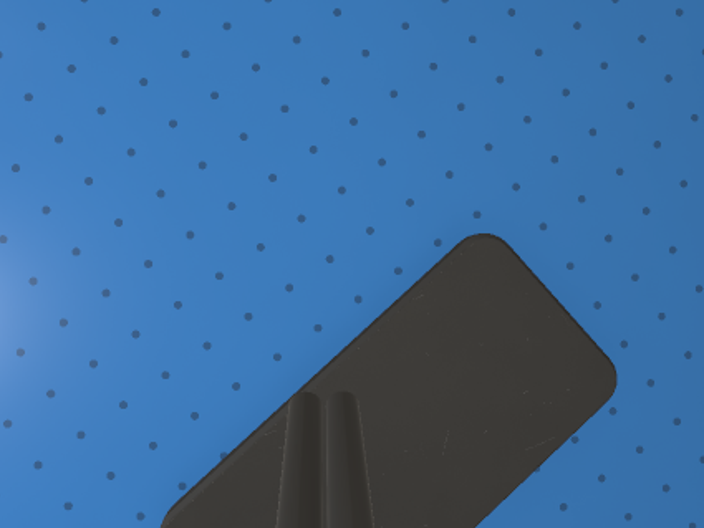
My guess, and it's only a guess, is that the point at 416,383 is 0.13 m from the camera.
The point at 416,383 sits 0.158 m from the camera.
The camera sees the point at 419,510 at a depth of 0.159 m.
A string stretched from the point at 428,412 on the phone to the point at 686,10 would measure 0.172 m.
